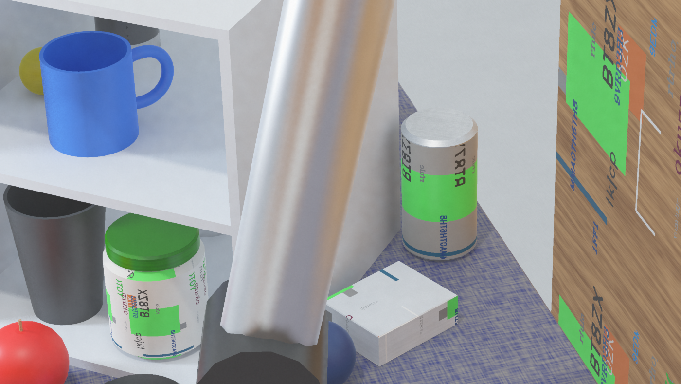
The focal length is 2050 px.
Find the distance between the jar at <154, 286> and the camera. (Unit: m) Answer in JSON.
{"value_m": 1.62}
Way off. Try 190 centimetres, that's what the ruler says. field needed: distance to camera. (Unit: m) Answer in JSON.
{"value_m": 1.9}
